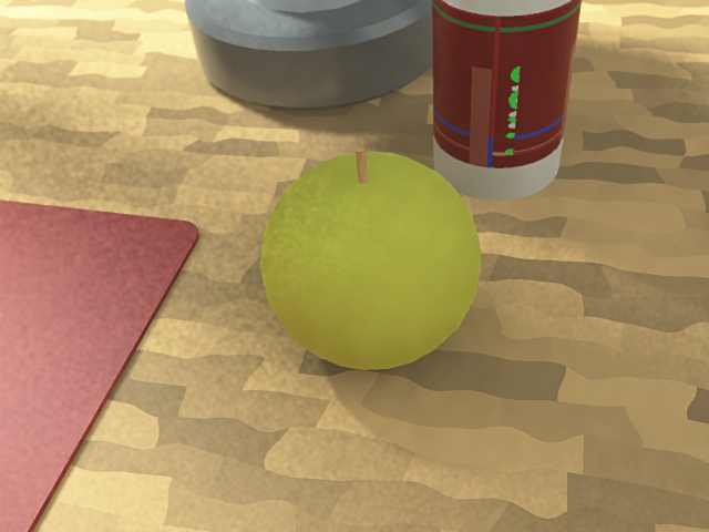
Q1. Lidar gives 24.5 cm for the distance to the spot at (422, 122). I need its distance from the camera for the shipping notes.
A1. 24.5 cm

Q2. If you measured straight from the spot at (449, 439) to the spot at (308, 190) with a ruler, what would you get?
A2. 6.1 cm

